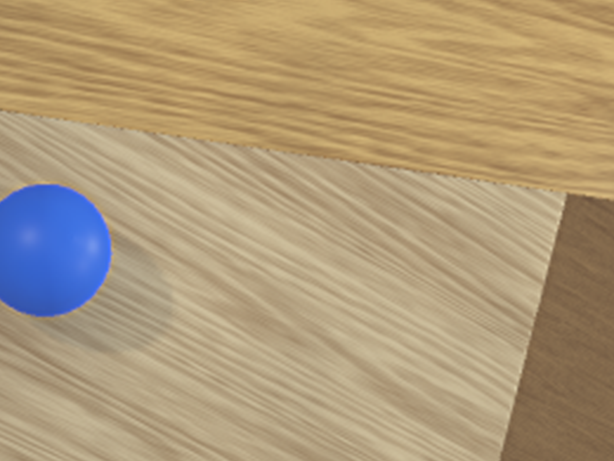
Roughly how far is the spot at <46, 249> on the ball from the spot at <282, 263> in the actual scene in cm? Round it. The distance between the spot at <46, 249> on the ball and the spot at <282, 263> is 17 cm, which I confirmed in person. 17
